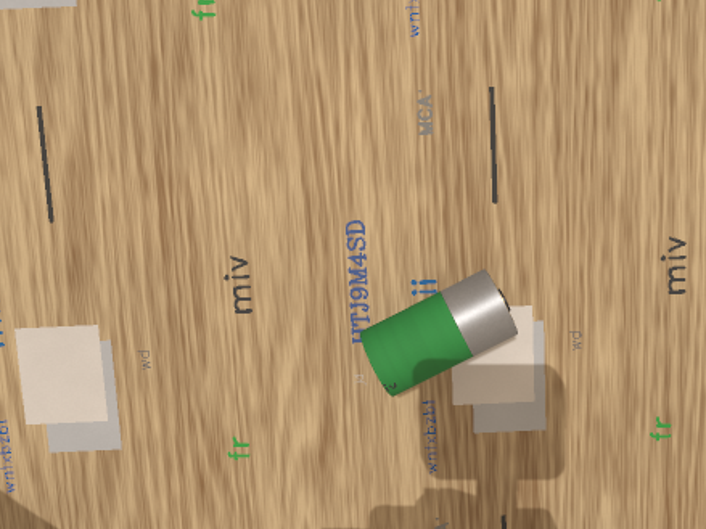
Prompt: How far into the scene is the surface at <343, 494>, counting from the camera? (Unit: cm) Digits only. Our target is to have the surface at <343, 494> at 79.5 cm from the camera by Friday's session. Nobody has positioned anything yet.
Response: 25.4

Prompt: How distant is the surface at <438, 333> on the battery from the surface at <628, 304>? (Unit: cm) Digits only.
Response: 7.7

